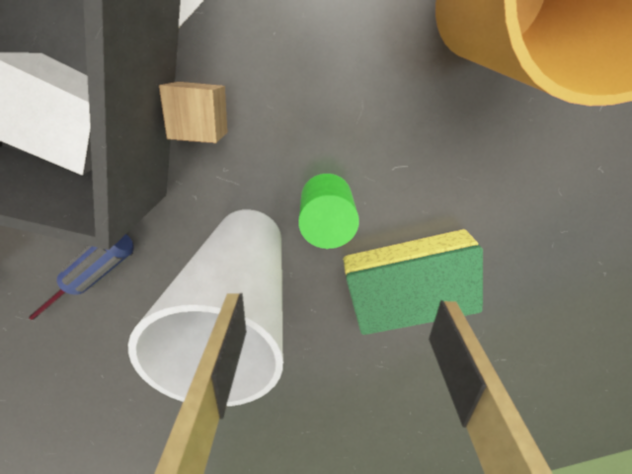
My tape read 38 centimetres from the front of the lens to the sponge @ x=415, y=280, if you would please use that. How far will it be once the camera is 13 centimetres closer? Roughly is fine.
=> 25 centimetres
